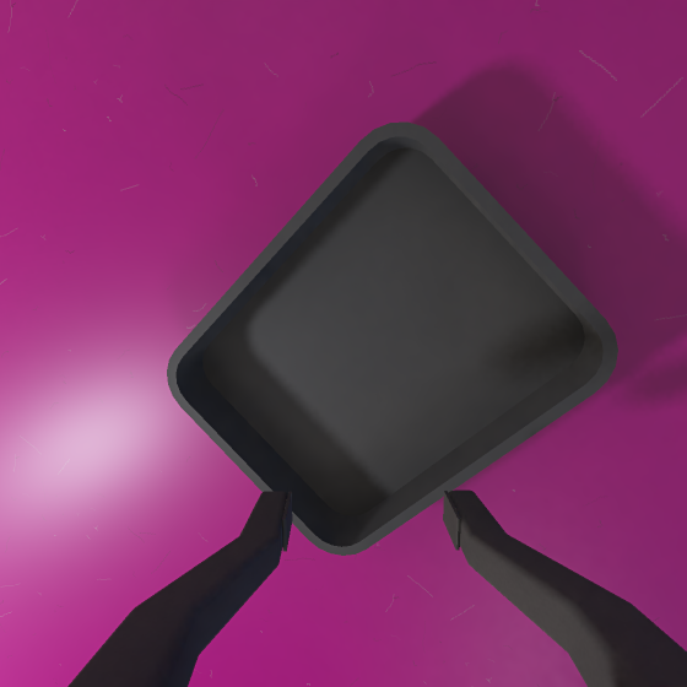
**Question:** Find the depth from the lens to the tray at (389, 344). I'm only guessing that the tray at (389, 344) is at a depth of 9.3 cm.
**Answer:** 18.3 cm.

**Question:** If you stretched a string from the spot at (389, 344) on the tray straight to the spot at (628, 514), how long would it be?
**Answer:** 12 cm.

